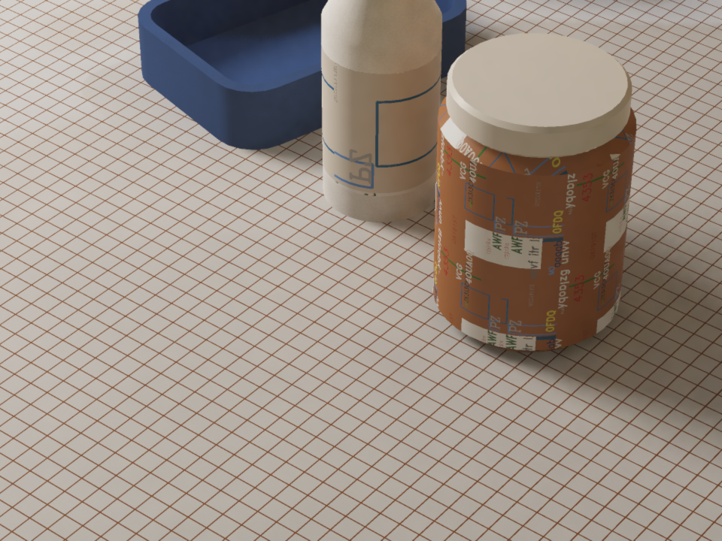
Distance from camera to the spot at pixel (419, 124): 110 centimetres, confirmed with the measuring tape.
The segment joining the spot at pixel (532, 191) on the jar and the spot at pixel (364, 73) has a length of 14 centimetres.
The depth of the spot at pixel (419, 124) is 110 centimetres.
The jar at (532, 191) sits 97.7 centimetres from the camera.
